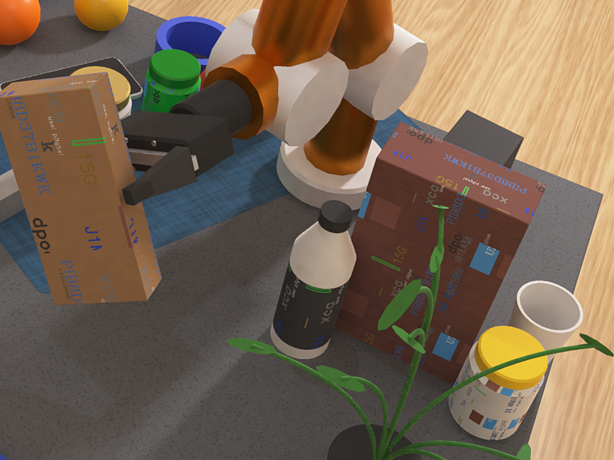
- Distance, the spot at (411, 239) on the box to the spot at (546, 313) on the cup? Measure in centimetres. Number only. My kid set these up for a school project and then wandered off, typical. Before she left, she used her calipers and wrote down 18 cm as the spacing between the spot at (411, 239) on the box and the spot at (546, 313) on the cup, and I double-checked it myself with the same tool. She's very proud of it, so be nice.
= 18
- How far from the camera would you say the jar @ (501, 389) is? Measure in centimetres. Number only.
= 91.5
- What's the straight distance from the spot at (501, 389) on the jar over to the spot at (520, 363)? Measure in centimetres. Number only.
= 2.6
